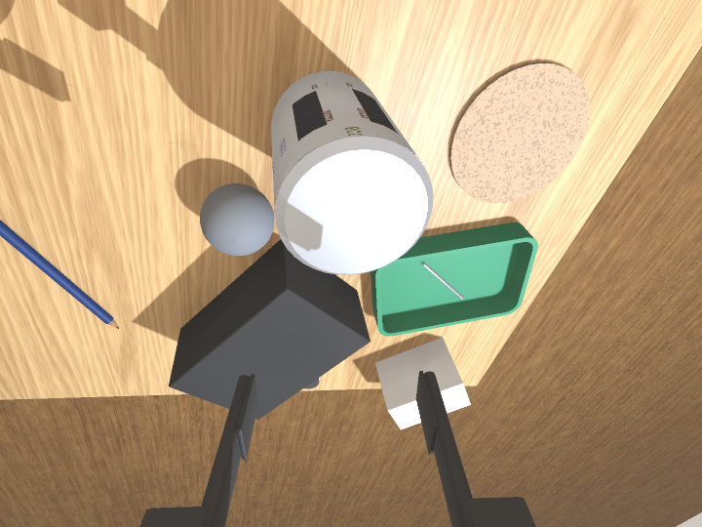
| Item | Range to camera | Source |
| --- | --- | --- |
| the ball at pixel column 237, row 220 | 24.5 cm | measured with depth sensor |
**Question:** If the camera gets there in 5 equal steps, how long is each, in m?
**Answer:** 0.049 metres

